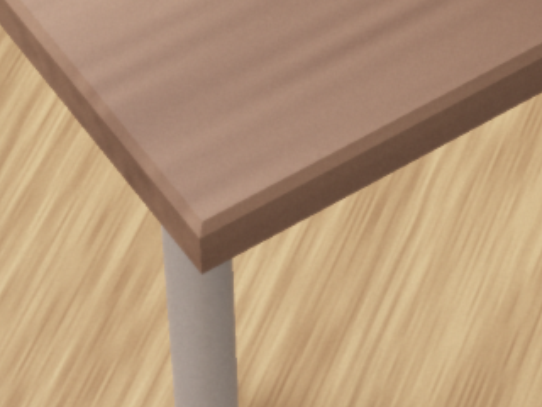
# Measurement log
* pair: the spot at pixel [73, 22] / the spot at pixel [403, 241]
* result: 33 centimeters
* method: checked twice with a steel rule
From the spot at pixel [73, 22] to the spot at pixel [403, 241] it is 33 centimeters.
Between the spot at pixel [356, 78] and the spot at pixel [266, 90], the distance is 0.9 centimeters.
